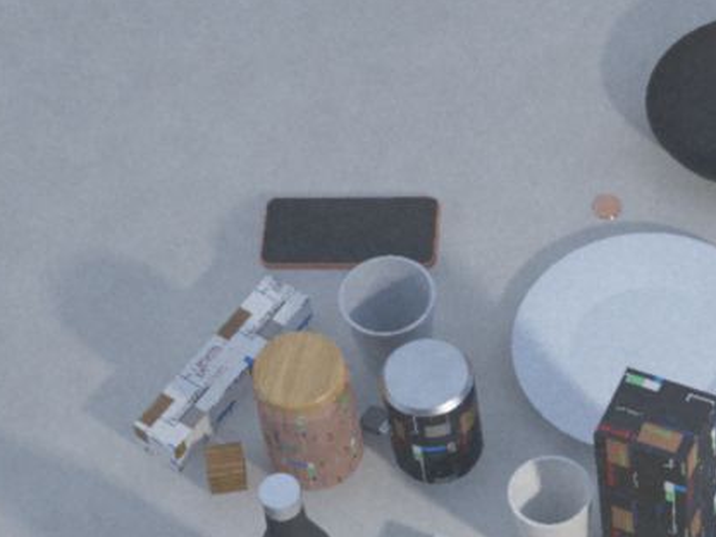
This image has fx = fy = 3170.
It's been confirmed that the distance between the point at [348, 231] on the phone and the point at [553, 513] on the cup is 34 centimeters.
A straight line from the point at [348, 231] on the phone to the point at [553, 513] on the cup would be 34 centimeters long.
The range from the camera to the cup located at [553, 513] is 248 centimeters.
